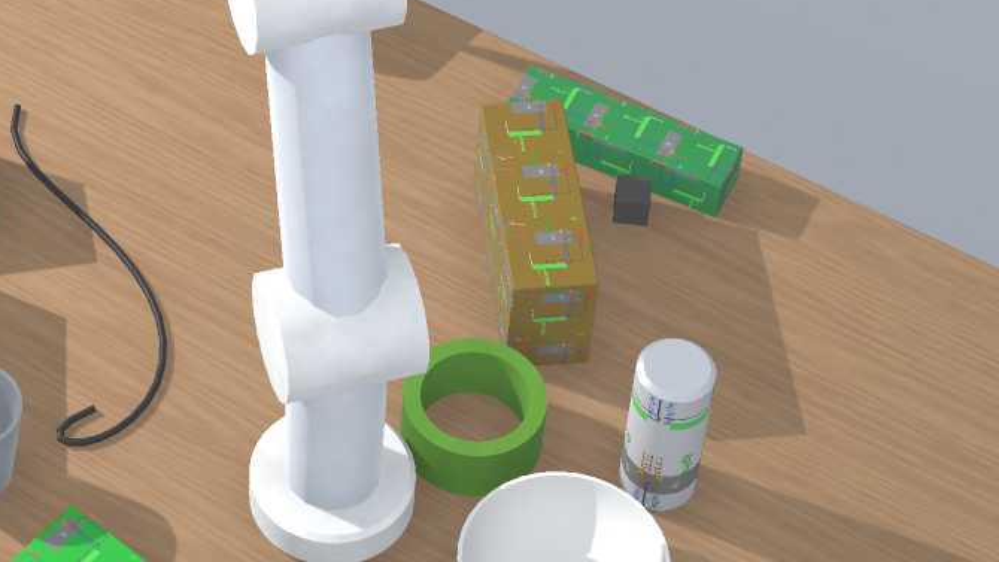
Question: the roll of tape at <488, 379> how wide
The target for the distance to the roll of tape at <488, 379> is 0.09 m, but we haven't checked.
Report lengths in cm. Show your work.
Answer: Depth: about 226.5 cm
Edges: (401, 412), (544, 422)
Span in the image = sqrt((544 - 401)^2 + (422 - 412)^2) = 143 px
Focal length: about 3300 px
Physical span = depth * span in the image / focal length = 226.5 * 143 / 3300 = 9.8 cm
